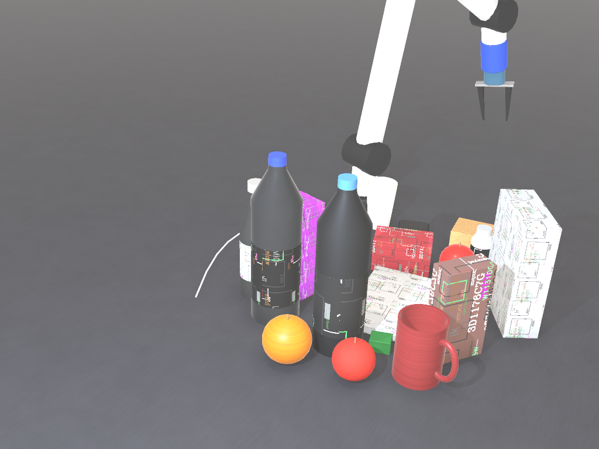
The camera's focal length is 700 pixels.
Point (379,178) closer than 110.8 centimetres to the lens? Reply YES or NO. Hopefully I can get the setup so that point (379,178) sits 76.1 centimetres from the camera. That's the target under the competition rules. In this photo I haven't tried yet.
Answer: NO
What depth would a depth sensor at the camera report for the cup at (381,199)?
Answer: approx. 153.8 centimetres
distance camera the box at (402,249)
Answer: approx. 138.6 centimetres
